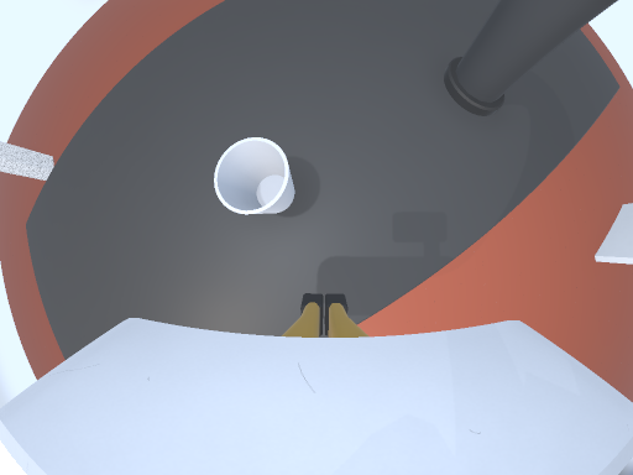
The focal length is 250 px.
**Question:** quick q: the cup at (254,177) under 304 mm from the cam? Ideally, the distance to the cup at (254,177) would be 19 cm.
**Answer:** yes

